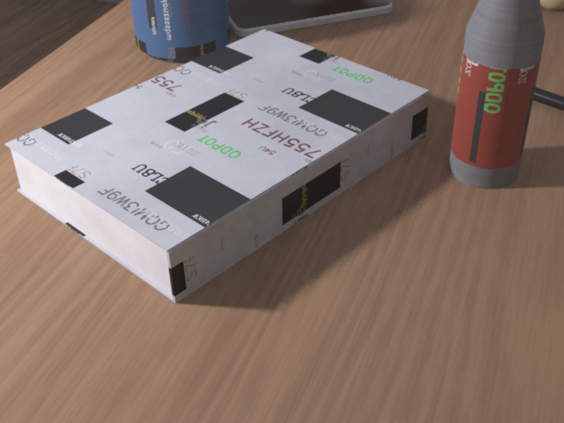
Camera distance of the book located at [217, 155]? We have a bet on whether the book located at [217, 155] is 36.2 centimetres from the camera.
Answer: Roughly 45.9 centimetres
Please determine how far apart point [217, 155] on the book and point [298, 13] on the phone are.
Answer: Roughly 28.1 centimetres
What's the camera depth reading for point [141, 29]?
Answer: Roughly 63 centimetres
